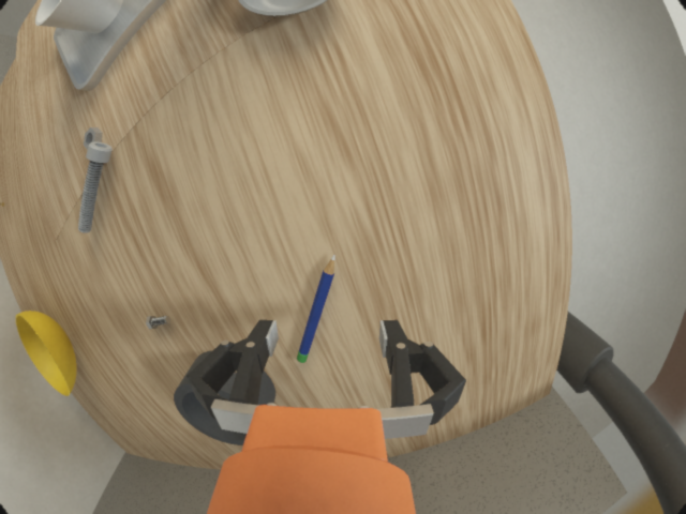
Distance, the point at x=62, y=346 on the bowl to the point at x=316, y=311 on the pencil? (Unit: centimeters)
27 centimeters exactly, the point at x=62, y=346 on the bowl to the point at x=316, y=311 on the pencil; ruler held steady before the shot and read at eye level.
27 centimeters
